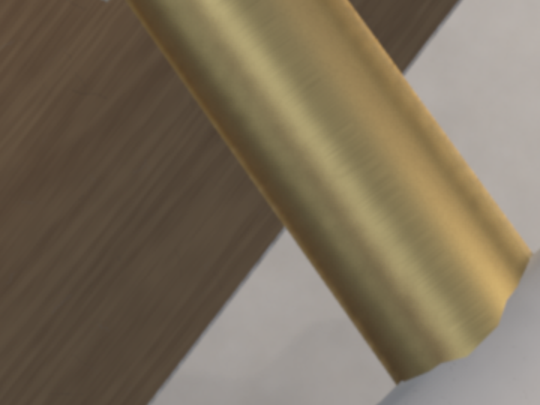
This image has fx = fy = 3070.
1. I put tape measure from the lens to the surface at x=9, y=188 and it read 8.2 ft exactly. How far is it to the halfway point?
4.1 ft
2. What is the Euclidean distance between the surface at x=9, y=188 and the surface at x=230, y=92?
4.1 ft
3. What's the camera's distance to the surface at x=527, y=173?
6 ft
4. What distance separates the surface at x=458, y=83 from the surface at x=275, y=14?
1.9 ft
